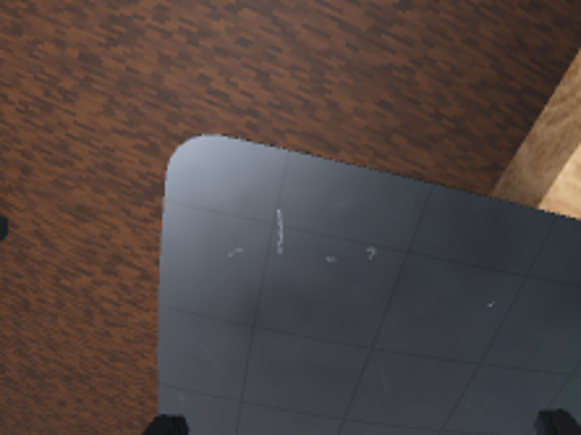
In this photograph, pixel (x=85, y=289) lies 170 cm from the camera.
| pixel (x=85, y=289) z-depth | 170 cm |
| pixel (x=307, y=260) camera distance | 15 cm |
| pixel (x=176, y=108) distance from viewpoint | 135 cm |
